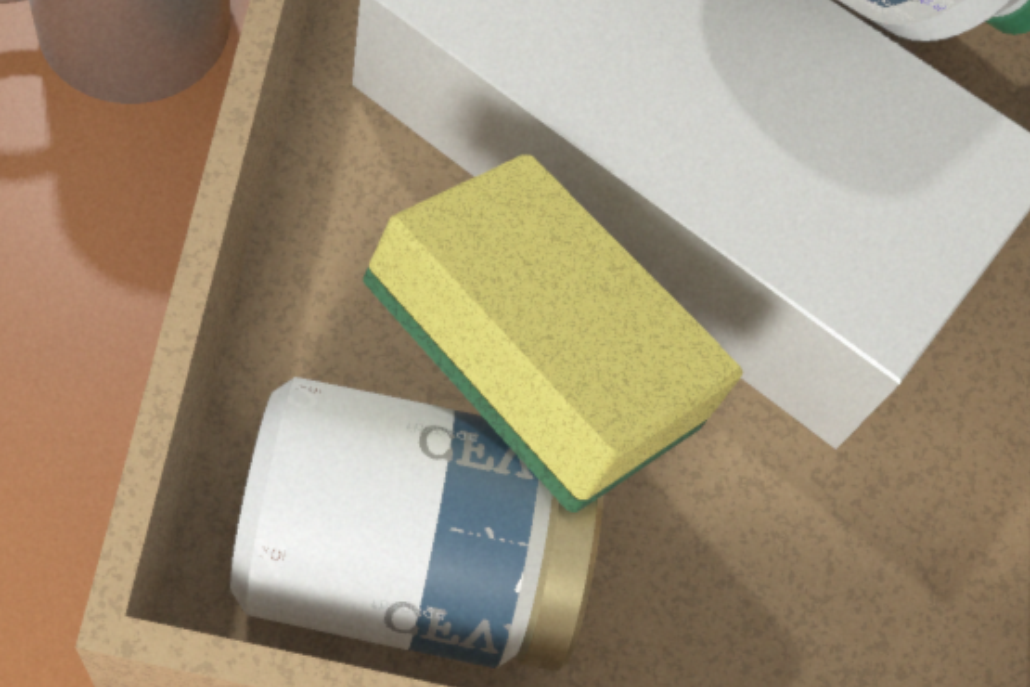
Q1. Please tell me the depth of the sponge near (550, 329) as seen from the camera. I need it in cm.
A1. 48 cm

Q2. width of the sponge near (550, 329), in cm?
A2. 6.8 cm

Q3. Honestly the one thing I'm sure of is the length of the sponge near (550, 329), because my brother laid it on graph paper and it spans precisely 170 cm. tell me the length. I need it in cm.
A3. About 10.1 cm, going by the photo. Is 170 cm a typo?

